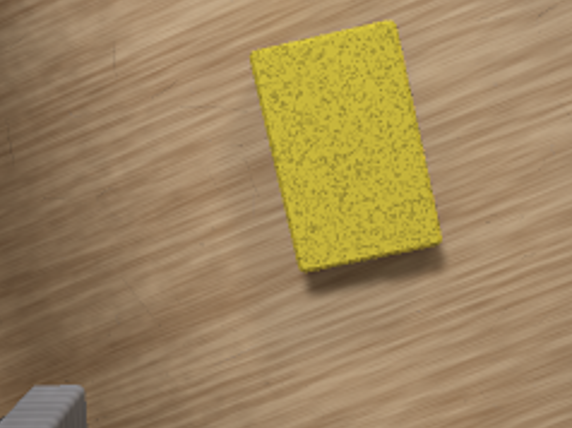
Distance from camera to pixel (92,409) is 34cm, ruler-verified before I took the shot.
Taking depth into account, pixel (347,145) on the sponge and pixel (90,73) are 9.6cm apart.
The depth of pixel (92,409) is 34cm.
